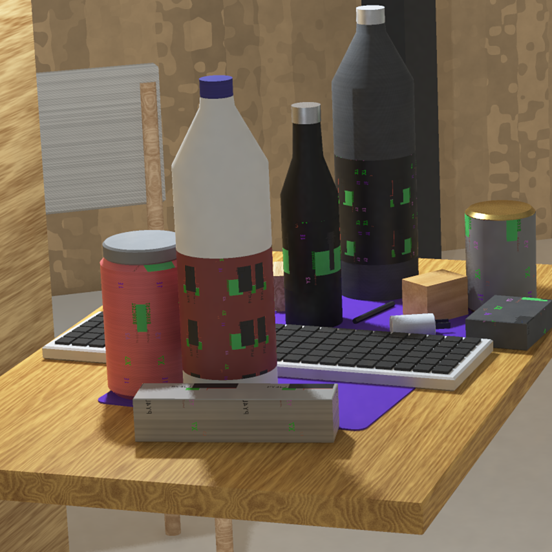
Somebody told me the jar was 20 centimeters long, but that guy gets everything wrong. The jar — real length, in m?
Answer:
0.15 m
